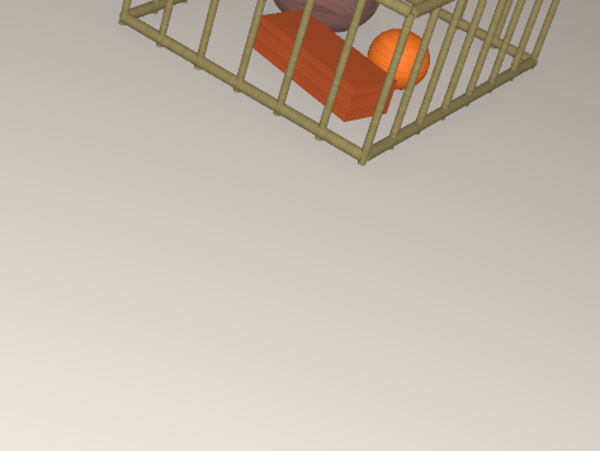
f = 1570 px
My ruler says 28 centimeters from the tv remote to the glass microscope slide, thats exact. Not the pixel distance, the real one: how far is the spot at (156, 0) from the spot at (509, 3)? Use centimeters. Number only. 37.9
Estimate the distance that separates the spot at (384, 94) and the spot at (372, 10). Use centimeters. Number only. 25.4
